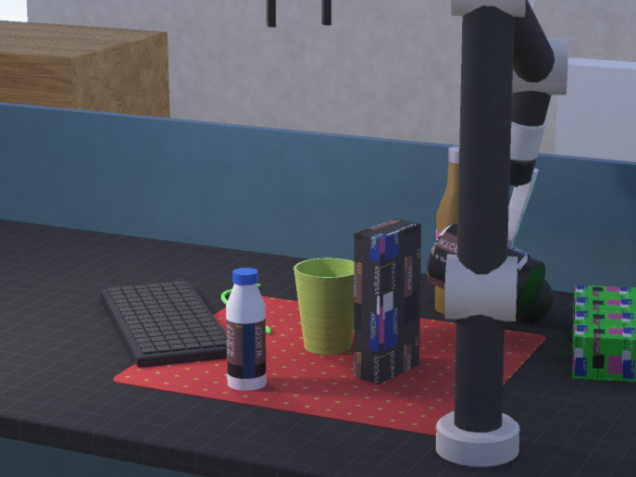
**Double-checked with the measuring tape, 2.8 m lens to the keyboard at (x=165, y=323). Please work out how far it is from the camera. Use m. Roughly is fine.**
2.8 m.

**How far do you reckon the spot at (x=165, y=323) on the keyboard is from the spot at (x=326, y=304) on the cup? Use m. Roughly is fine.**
0.3 m.

